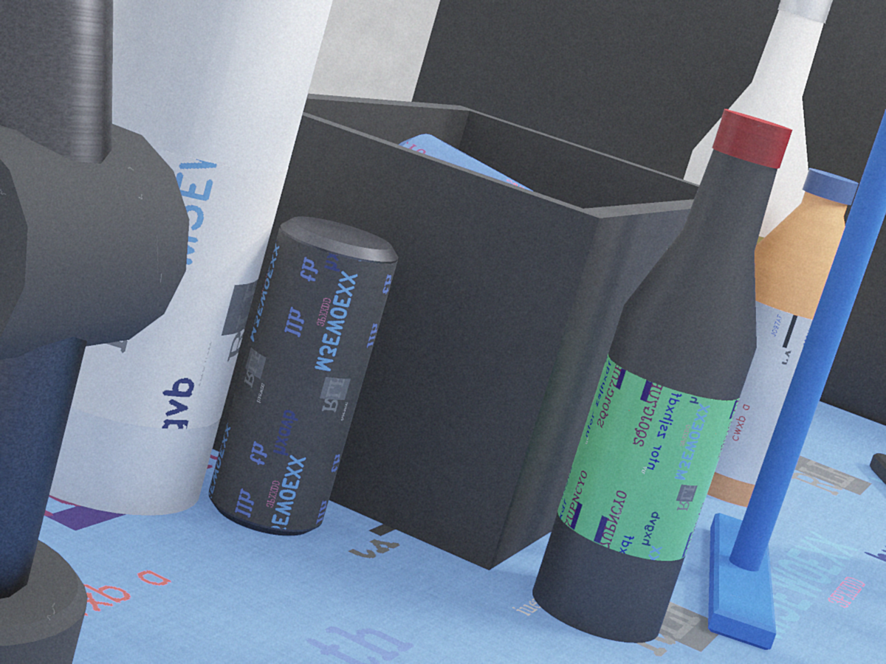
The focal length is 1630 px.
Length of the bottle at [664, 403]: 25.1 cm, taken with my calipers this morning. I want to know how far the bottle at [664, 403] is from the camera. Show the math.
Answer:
Physical size ≈ 25.1 cm, as given
Edge pixels: (587, 633), (759, 118)
Size in pixels = √((759 - 587)² + (633 - 118)²) = 543 px
Distance from the camera = focal length · physical size / size in pixels = 1630 · 25.1 / 543 = 75.3 cm
